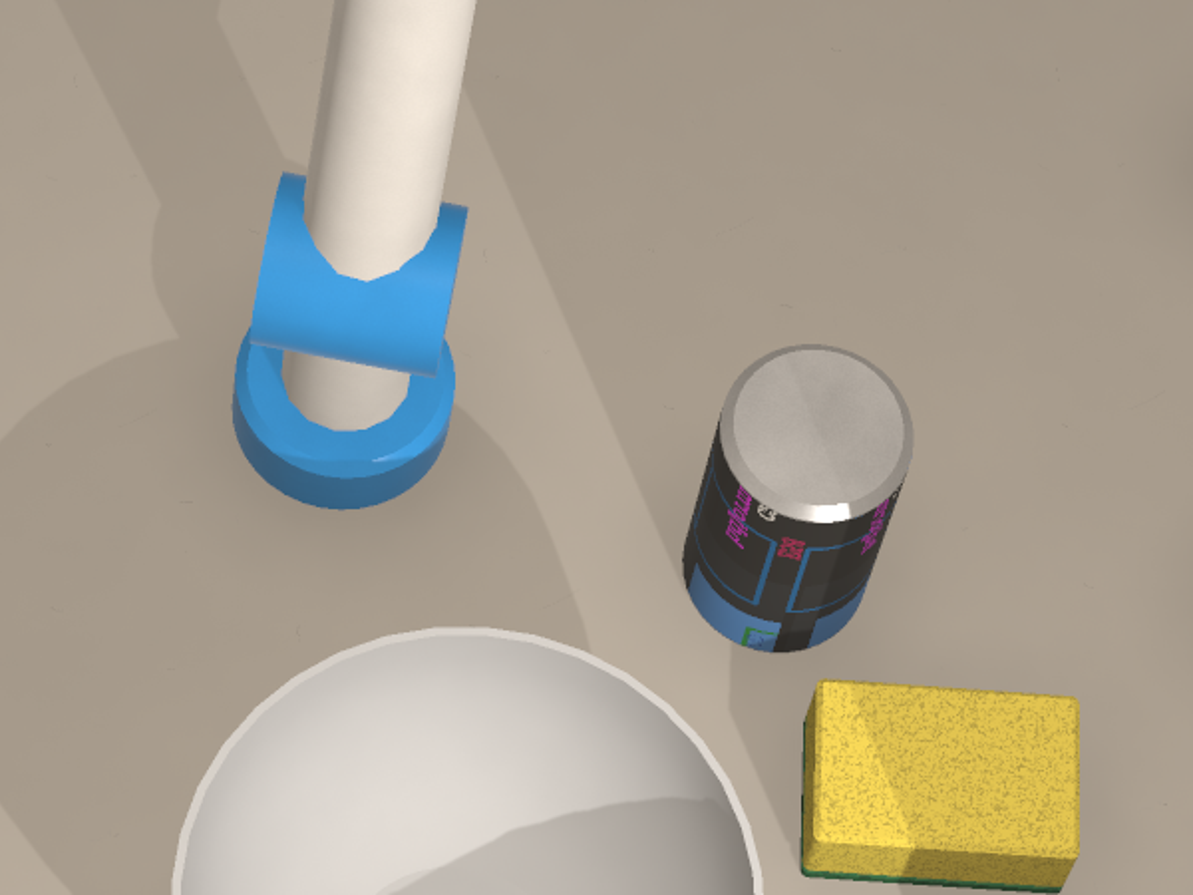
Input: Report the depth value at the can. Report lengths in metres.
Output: 1.83 m
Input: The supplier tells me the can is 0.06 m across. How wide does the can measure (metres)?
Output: 0.06 m
